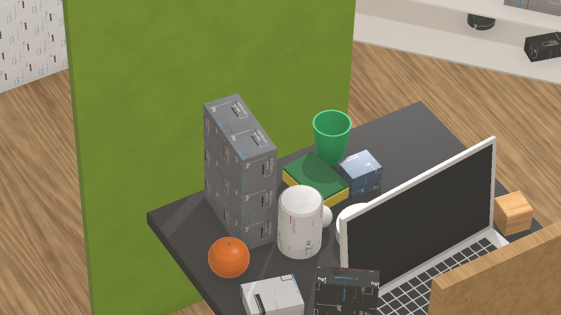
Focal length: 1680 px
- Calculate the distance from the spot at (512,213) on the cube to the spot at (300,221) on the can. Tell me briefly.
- Roughly 37 cm.
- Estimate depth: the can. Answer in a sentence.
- I'd estimate 274 cm.
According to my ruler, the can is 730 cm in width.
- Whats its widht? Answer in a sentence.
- That 730 cm doesn't fit this picture. I'd estimate 7 cm.
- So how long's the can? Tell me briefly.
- close to 13 cm
